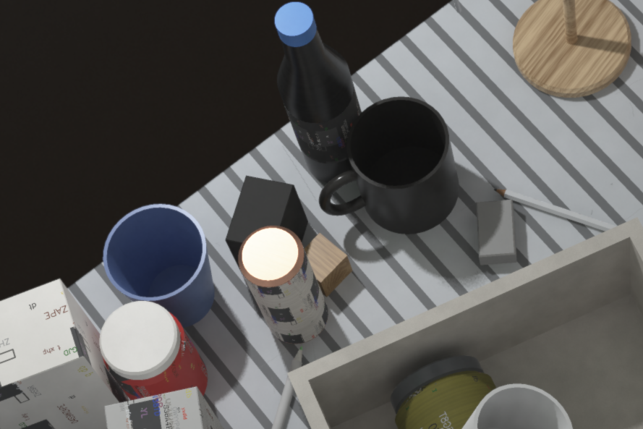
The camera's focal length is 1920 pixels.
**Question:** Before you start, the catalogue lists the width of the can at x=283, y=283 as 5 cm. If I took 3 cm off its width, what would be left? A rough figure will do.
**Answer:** 2 cm.

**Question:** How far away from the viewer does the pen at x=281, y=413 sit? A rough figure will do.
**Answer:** 155 cm.

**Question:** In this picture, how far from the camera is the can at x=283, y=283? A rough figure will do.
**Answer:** 146 cm.

